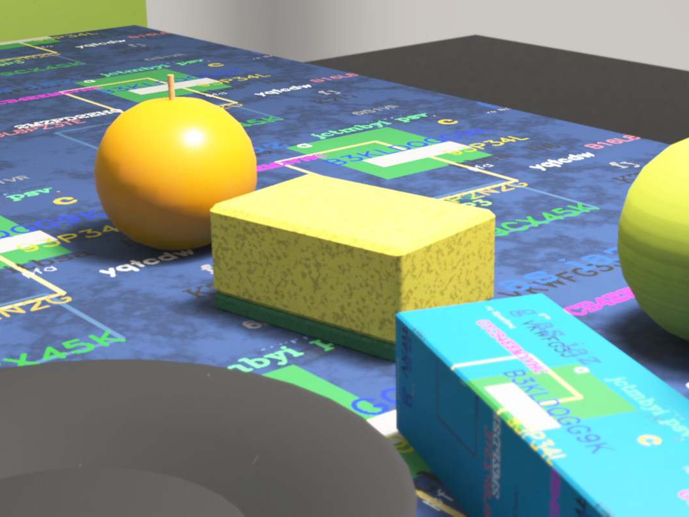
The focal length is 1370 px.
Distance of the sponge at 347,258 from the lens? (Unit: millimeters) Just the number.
453
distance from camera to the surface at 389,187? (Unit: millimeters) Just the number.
655
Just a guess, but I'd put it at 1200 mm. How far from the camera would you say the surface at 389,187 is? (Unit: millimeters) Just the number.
655
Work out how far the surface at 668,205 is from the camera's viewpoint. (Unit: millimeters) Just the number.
432
